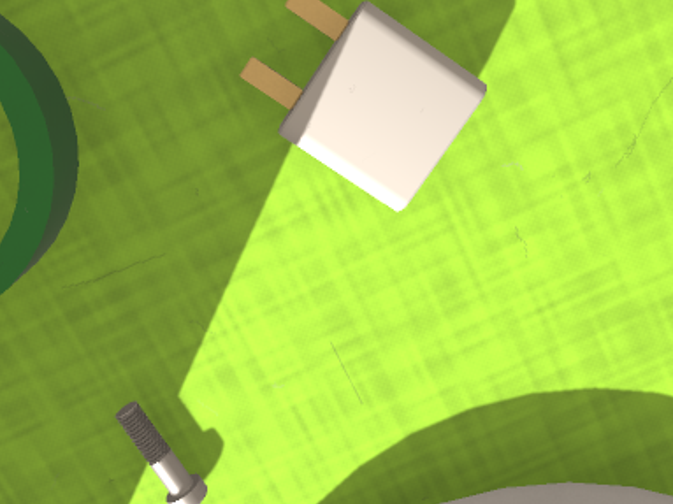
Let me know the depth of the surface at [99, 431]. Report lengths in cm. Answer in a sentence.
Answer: Along the camera's viewing axis, the surface at [99, 431] is 24.8 cm out.
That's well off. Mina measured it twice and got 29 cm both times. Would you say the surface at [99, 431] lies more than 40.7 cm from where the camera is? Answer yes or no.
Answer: no
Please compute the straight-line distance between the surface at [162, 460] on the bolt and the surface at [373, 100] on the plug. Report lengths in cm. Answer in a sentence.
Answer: The surface at [162, 460] on the bolt and the surface at [373, 100] on the plug are 14.6 cm apart.
